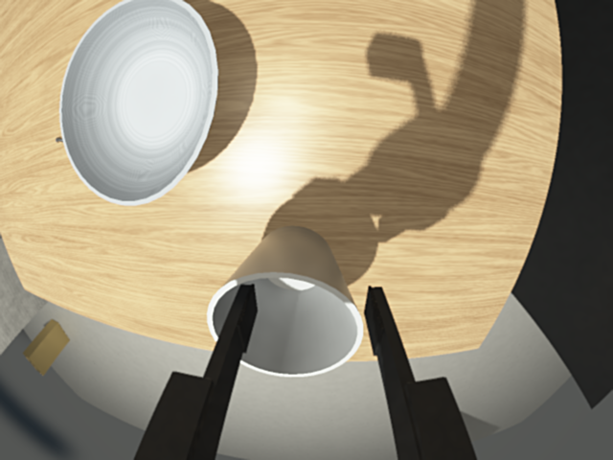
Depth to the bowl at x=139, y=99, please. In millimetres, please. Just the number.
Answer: 142
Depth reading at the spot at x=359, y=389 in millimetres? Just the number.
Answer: 1473
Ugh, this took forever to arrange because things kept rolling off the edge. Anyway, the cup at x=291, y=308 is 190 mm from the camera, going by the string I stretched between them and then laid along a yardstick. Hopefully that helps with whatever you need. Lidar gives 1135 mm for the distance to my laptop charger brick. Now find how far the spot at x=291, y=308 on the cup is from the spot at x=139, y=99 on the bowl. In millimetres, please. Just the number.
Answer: 202
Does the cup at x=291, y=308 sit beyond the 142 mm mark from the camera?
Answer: Yes.
